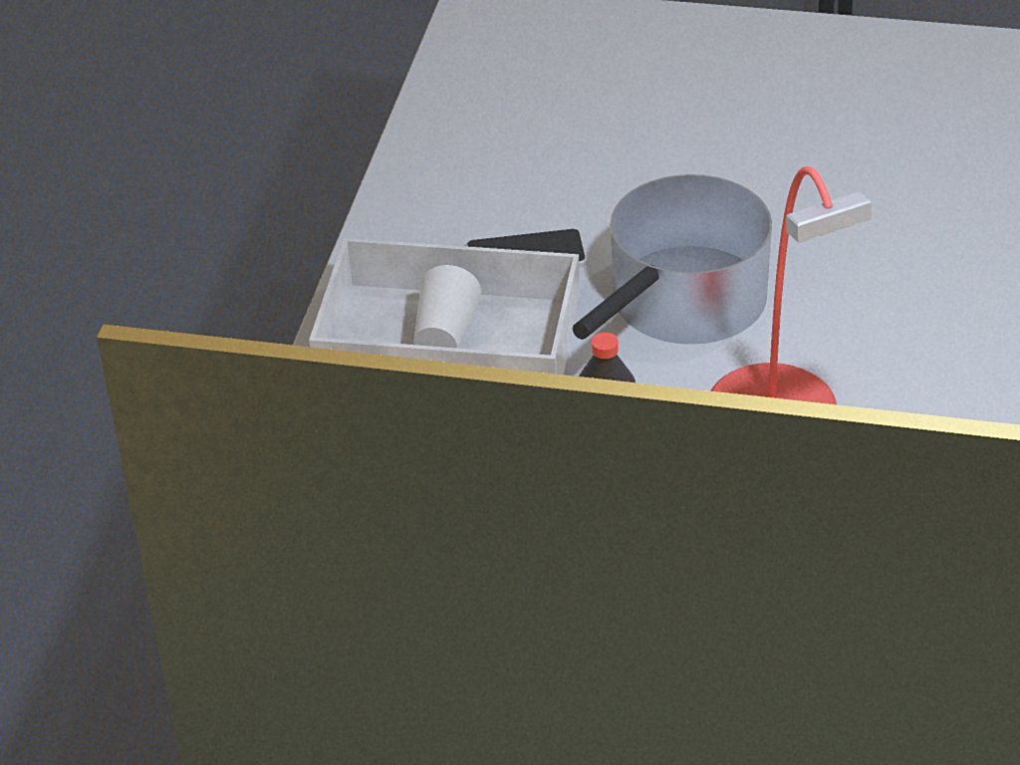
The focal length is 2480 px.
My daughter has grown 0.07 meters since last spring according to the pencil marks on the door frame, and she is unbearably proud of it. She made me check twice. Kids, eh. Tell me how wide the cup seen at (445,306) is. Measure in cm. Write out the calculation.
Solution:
Depth ≈ 305.1 cm
Opposite edges: (418, 303), (474, 310)
Size in pixels = √((474 − 418)² + (310 − 303)²) = 56 px
Physical size = depth × size in pixels / focal length = 305.1 × 56 / 2480 = 6.9 cm
